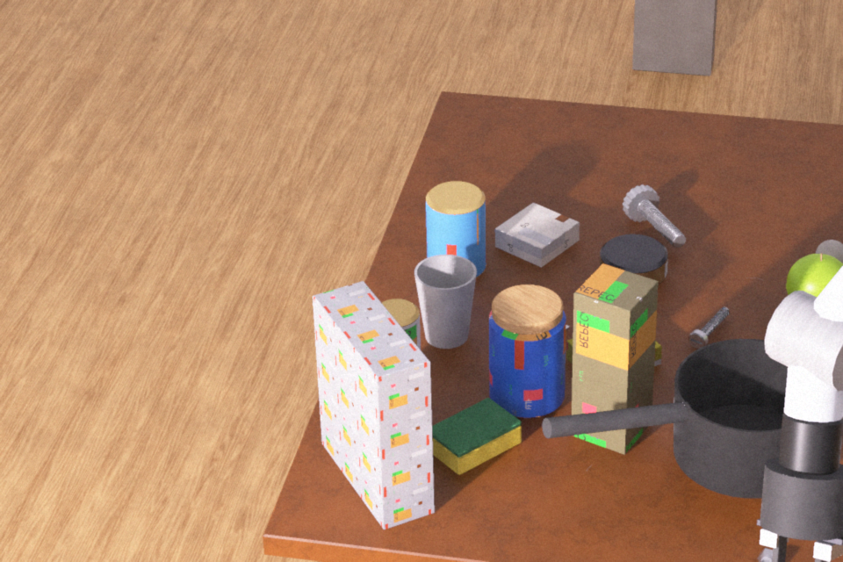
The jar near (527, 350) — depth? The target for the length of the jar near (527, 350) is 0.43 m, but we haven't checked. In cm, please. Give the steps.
Physical size ≈ 15.3 cm
Endpoints: (527, 284), (527, 417)
Size in pixels = 417 − 284 = 133 px
Focal length ≈ 2180 px
Distance from the camera = focal length × physical size / size in pixels = 2180 × 15.3 / 133 = 250.8 cm
